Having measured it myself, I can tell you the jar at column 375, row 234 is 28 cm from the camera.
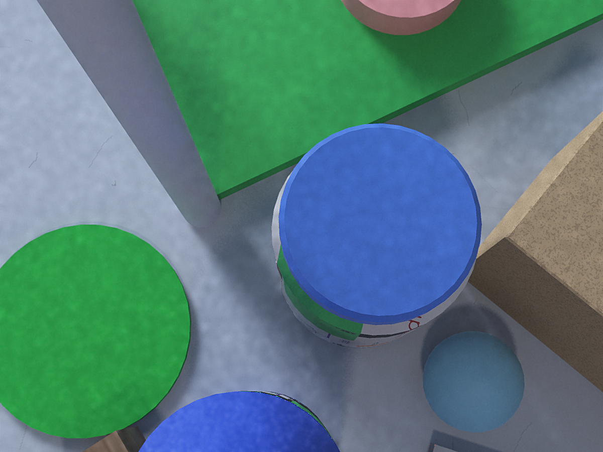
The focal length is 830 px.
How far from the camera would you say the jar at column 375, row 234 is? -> Using the given value, 28 cm.
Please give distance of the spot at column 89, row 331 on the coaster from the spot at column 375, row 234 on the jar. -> 16.8 cm
